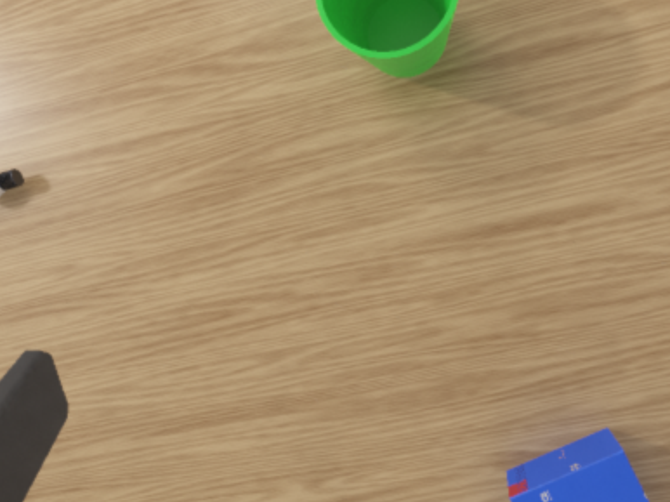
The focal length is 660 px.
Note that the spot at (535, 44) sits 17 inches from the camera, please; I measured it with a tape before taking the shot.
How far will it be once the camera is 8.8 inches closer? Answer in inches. 8.2 inches
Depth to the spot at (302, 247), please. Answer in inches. 18.4 inches
